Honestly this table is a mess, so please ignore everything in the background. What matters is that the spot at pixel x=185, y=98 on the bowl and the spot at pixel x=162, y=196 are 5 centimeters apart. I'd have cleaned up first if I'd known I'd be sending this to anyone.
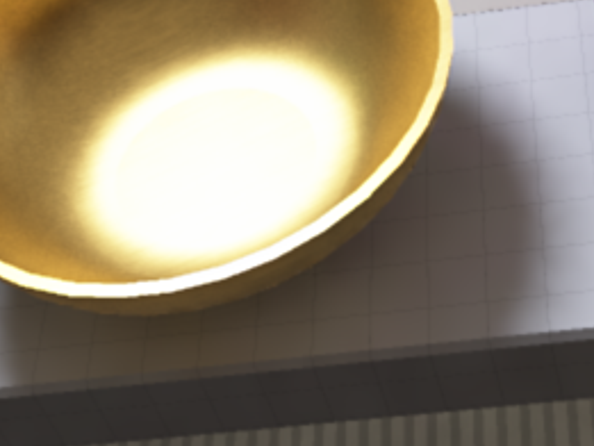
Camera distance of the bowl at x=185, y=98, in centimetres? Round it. 65 centimeters
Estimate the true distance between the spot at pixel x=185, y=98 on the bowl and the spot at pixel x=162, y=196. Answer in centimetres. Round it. 5 centimeters
